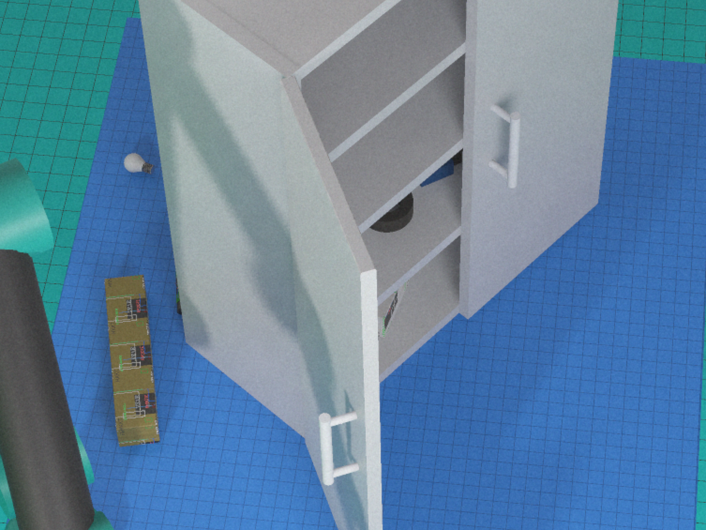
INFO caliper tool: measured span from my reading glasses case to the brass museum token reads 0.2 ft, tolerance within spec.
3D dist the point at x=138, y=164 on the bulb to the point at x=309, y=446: 1.5 ft
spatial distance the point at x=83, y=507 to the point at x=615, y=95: 3.7 ft
